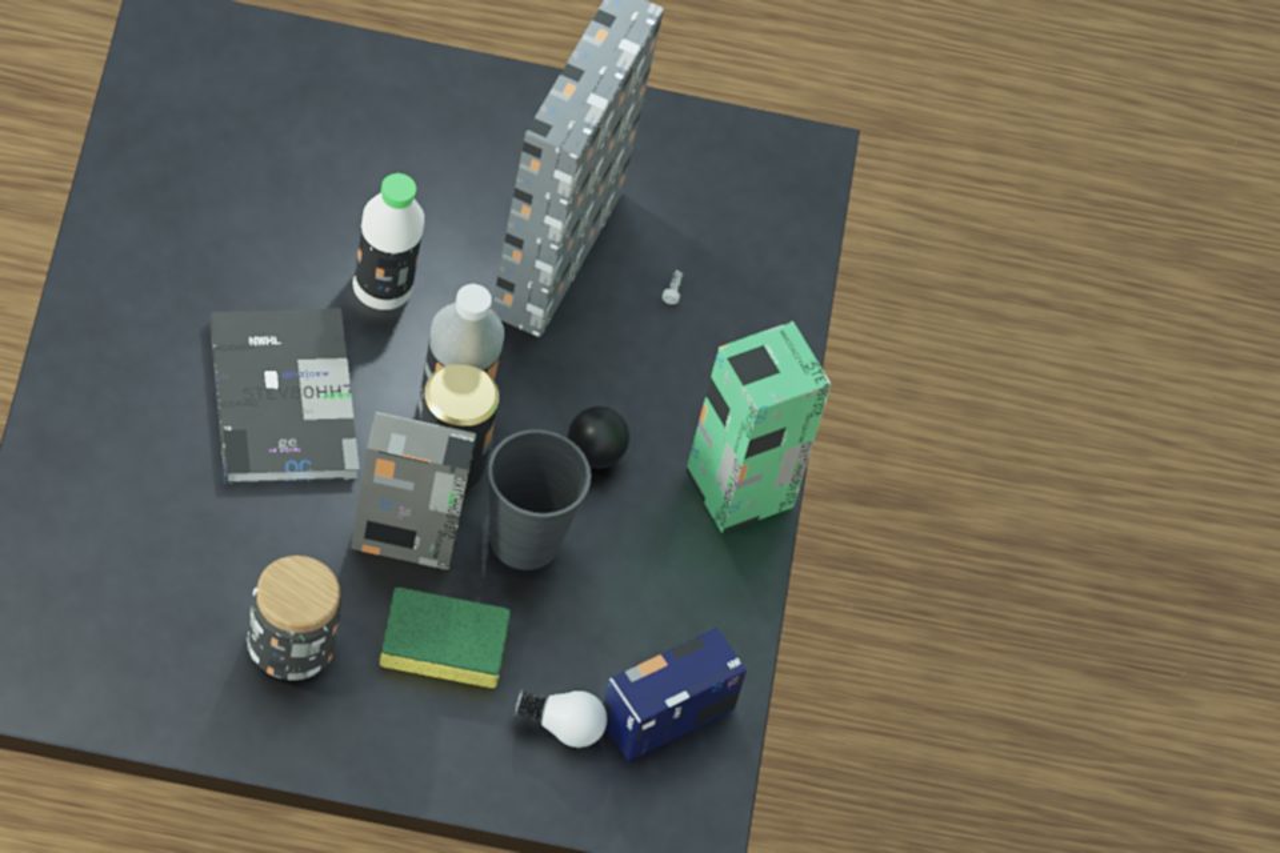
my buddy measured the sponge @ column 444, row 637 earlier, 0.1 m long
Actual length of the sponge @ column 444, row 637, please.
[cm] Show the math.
True size ≈ 10.0 cm (given)
Answer: 10.0 cm
